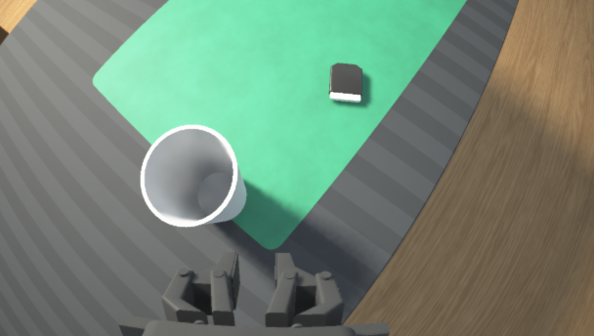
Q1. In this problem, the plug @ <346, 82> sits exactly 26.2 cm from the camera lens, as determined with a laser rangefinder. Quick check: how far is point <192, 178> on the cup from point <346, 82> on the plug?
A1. About 14.6 cm

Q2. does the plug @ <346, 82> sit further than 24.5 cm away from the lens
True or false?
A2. True

